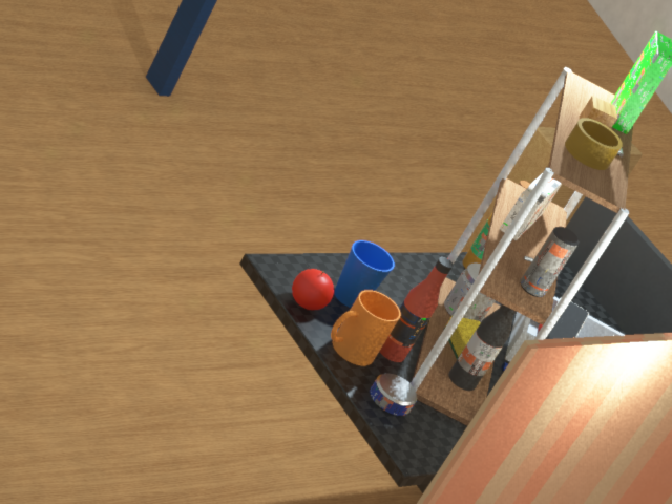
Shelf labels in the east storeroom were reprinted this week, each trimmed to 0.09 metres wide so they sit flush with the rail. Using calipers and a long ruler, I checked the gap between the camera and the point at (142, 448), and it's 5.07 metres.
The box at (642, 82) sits 4.16 metres from the camera.
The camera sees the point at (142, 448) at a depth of 5.07 metres.
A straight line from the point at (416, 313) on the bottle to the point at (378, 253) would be 0.24 metres long.
